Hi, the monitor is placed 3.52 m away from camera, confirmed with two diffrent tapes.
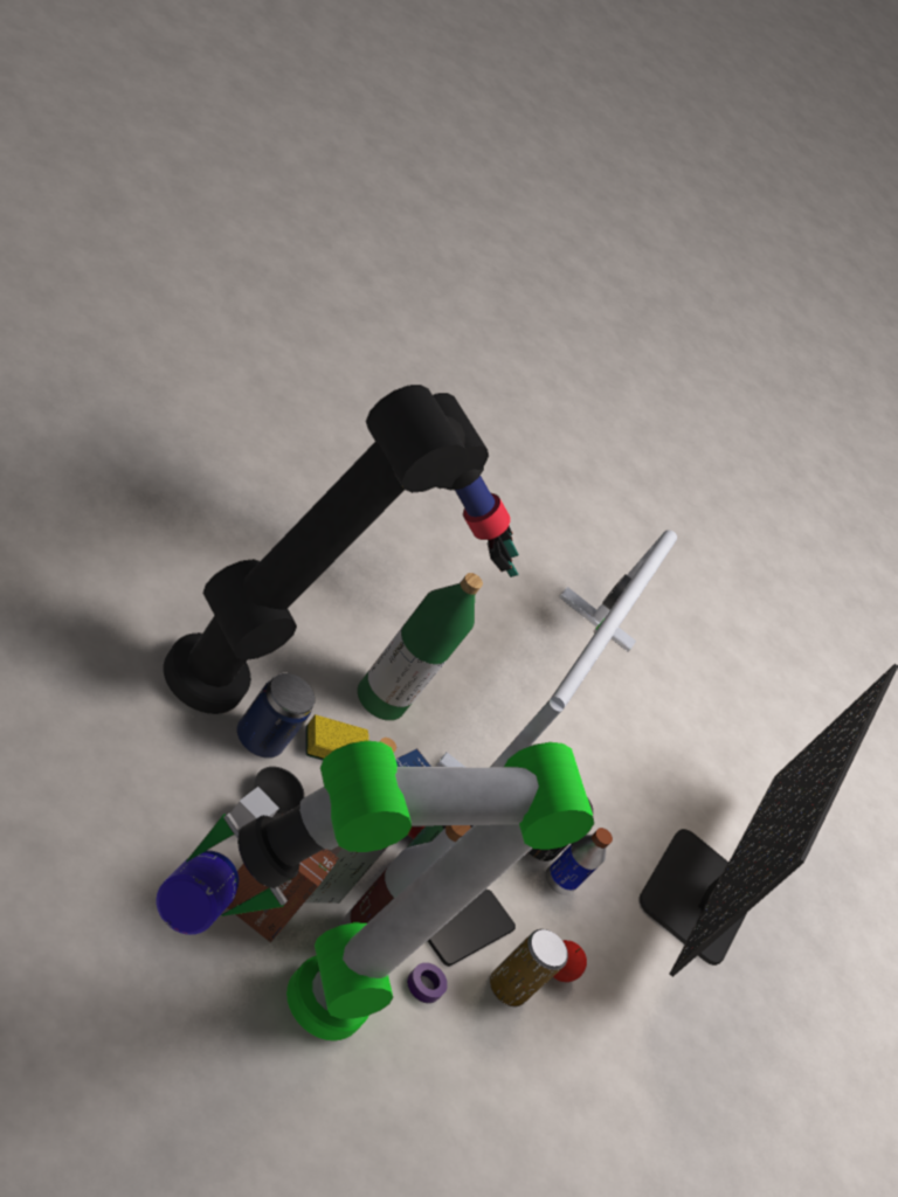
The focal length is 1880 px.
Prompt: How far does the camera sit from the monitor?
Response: 3.52 m

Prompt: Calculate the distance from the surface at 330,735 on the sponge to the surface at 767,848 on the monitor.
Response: approx. 0.85 m

